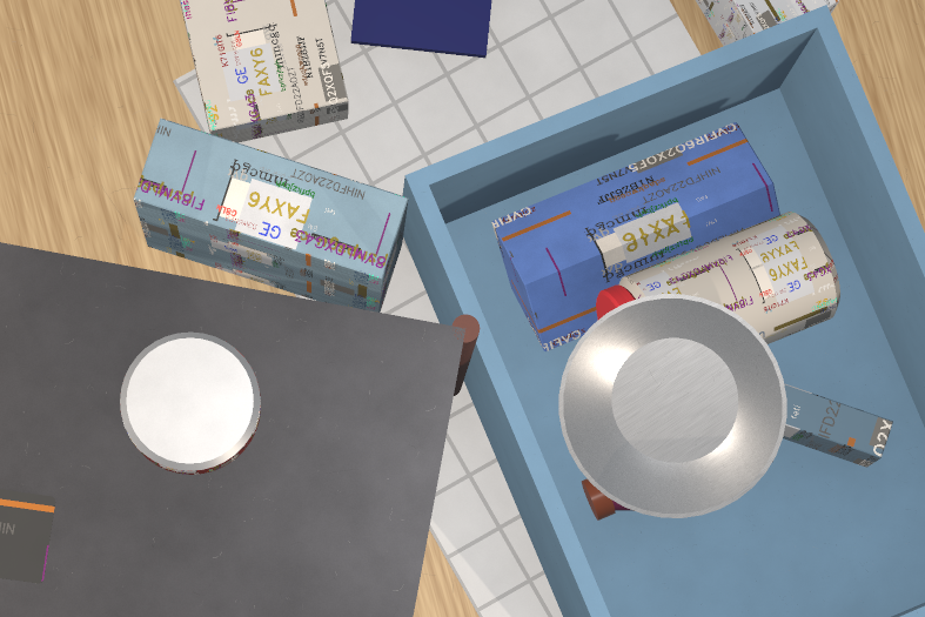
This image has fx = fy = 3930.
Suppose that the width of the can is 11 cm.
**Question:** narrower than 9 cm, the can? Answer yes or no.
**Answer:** no

